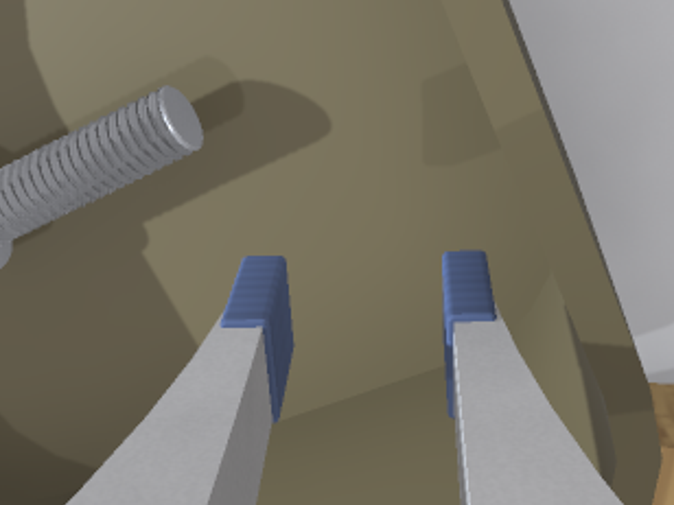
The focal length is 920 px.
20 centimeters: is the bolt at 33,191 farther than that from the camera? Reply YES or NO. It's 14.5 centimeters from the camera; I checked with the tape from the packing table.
NO
